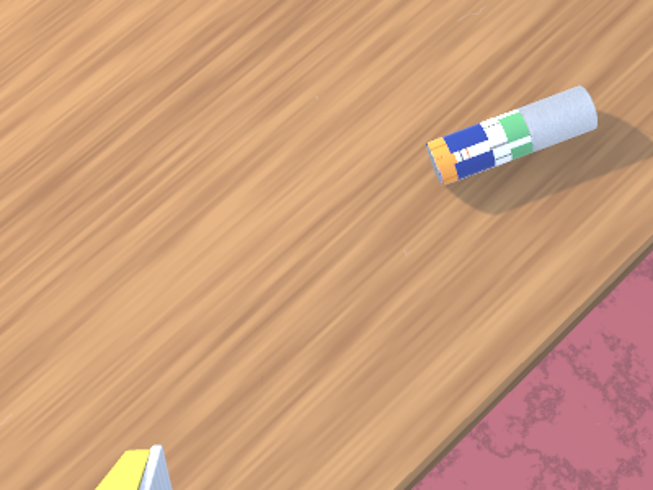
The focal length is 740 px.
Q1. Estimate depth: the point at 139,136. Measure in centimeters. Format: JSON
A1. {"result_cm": 33}

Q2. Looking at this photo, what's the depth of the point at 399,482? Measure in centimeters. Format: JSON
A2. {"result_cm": 26.1}

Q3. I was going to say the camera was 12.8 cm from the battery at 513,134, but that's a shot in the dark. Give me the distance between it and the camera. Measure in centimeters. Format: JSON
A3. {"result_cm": 27.6}

